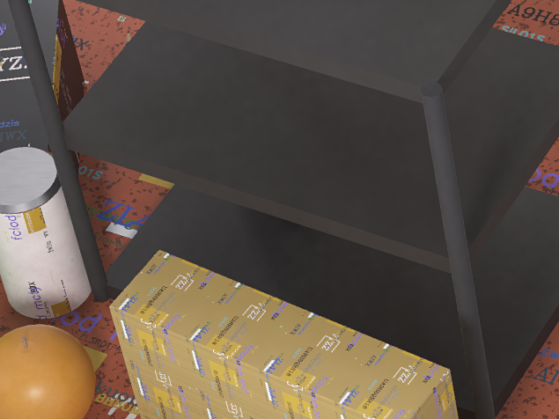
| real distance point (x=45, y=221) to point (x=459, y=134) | 31 cm |
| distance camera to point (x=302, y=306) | 225 cm |
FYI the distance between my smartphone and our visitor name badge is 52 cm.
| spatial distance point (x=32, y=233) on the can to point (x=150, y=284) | 18 cm |
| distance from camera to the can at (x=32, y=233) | 223 cm |
